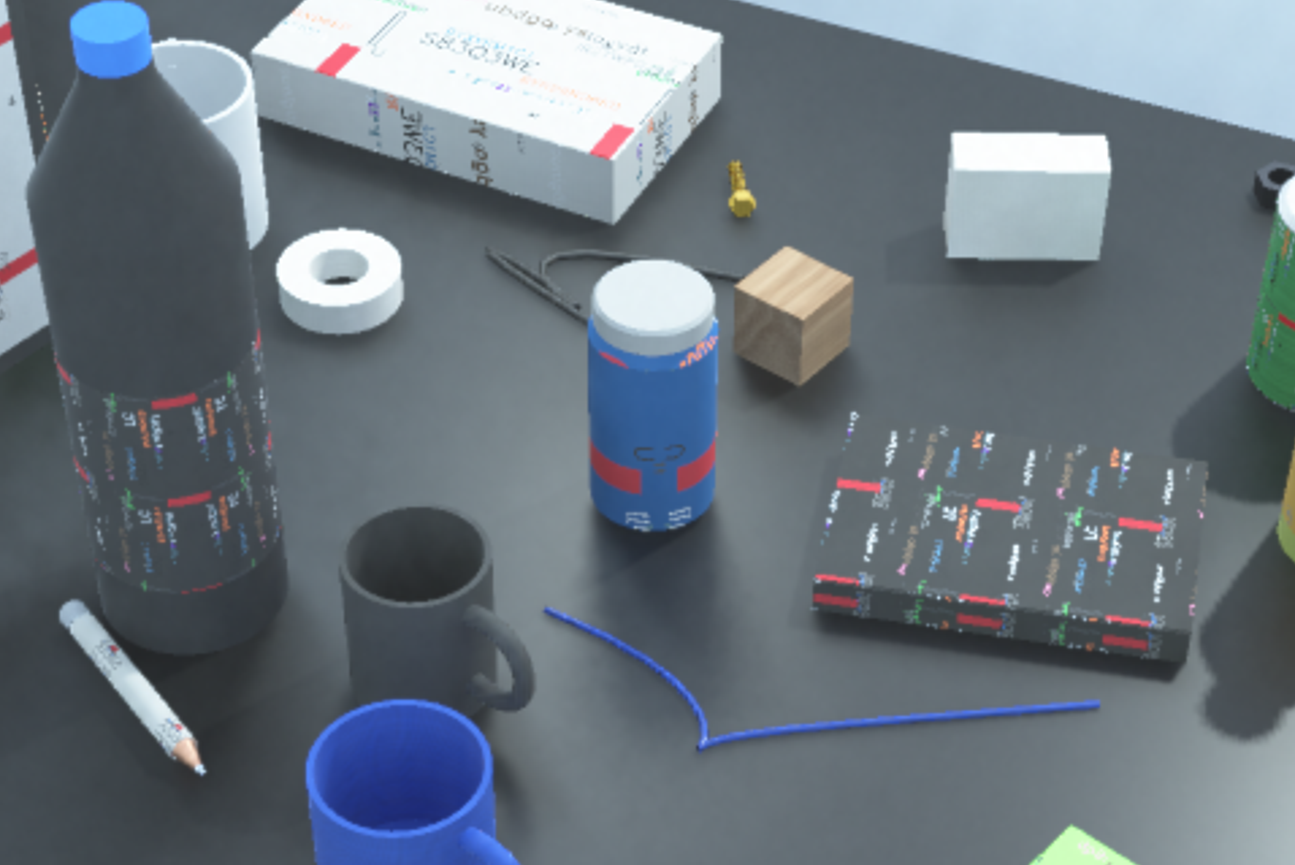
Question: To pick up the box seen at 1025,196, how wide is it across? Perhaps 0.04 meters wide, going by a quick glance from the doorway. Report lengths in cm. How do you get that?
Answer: Distance ≈ 149.8 cm
Edge pixels: (947, 194), (1107, 199)
Apparent size = √((1107 − 947)² + (199 − 194)²) = 160 px
Focal length ≈ 2840 px
Actual size = distance × apparent size / focal length = 149.8 × 160 / 2840 = 8.4 cm
